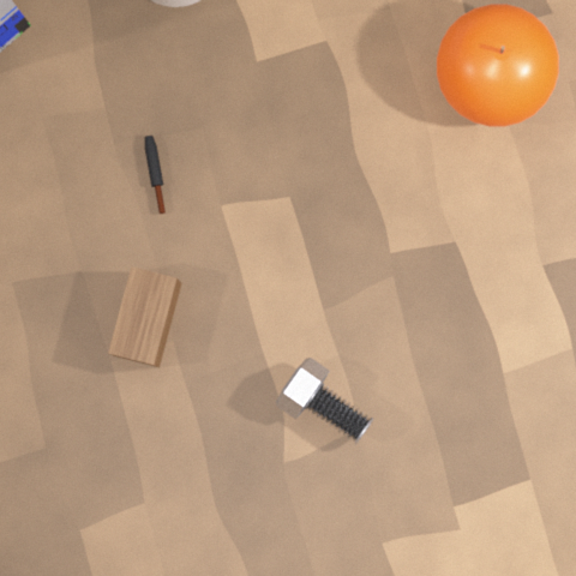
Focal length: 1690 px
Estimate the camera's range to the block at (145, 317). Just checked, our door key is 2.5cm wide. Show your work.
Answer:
Physical span ≈ 3.1 cm
Edges: (120, 310), (170, 323)
Apparent span = √((170 - 120)² + (323 - 310)²) = 52 px
Distance = focal length · physical span / apparent span = 1690 · 3.1 / 52 = 100.8 cm
